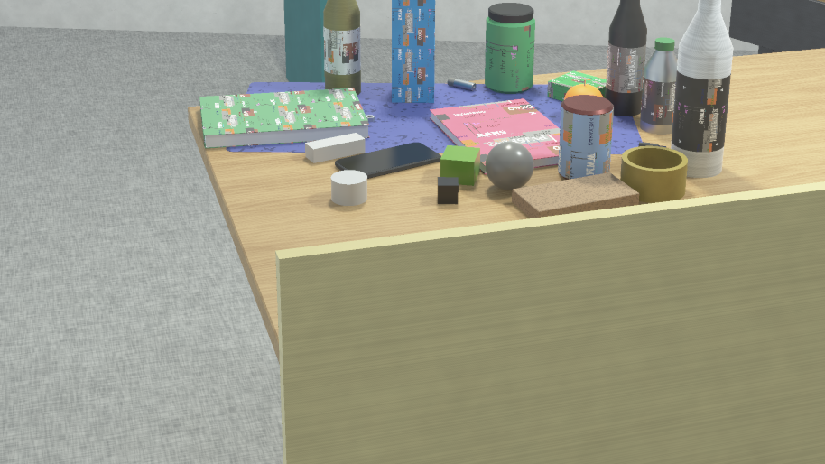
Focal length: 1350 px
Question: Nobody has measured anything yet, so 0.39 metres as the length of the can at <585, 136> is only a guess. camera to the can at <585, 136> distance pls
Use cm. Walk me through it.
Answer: Physical size ≈ 11.5 cm
Opposite edges: (584, 176), (587, 95)
Size in the image = √((587 − 584)² + (176 − 95)²) = 81 px
Distance = focal length × physical size ÷ size in the image = 1350 × 11.5 ÷ 81 = 191.7 cm
